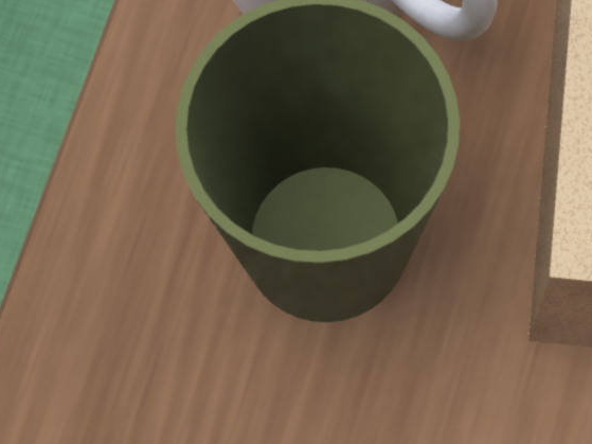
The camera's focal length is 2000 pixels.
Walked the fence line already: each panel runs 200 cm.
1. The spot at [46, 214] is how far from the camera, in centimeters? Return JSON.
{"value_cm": 63}
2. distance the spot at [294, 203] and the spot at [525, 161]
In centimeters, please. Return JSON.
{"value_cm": 7}
